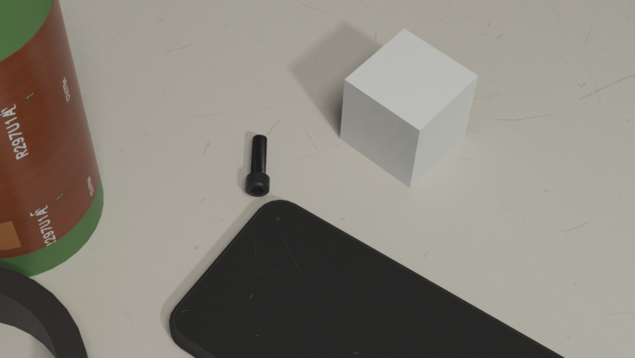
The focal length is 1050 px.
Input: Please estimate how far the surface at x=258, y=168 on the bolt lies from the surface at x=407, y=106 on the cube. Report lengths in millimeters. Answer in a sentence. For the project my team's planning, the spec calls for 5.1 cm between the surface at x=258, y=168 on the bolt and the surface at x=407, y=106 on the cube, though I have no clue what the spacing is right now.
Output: Between the surface at x=258, y=168 on the bolt and the surface at x=407, y=106 on the cube, the distance is 63 millimetres.
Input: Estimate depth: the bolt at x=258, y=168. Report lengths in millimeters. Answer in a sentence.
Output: Measured from the camera, the bolt at x=258, y=168 is 406 millimetres away.
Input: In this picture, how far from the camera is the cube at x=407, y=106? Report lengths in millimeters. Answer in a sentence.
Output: The range from the camera to the cube at x=407, y=106 is 389 millimetres.
